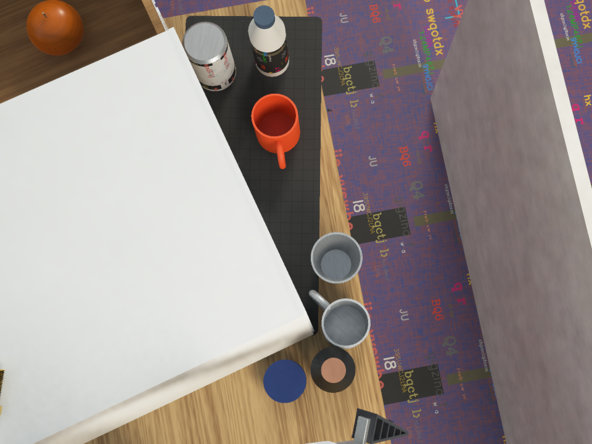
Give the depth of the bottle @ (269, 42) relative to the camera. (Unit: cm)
112.9 centimetres

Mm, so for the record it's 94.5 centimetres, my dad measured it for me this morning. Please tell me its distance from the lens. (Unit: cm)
94.5 centimetres

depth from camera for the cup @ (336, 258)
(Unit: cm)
99.7 centimetres

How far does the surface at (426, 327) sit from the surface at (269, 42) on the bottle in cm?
80.8 centimetres

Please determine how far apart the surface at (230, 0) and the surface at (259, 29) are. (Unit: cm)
82.1 centimetres

